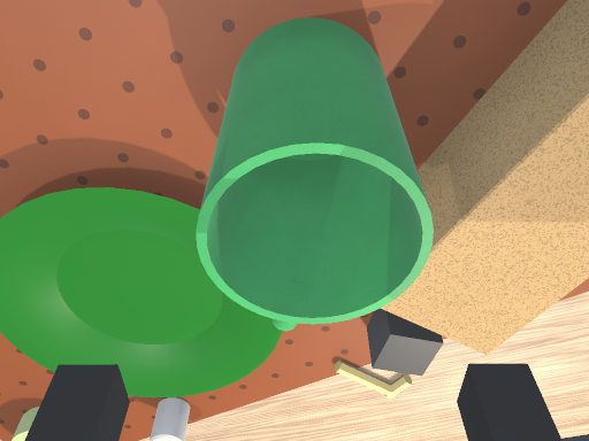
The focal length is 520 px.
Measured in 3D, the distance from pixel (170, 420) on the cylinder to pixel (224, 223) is 0.234m.
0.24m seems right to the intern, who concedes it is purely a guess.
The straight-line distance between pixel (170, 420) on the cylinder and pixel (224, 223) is 0.234m.
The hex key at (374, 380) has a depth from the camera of 0.346m.
